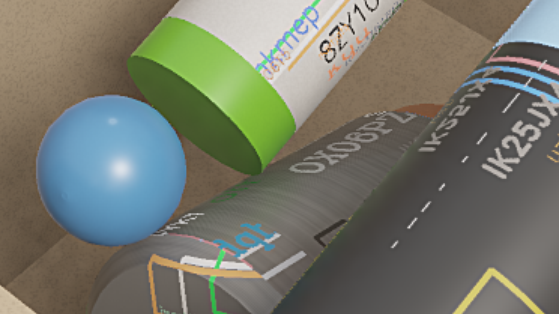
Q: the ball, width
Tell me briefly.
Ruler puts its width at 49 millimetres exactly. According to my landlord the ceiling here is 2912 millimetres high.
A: 49 millimetres
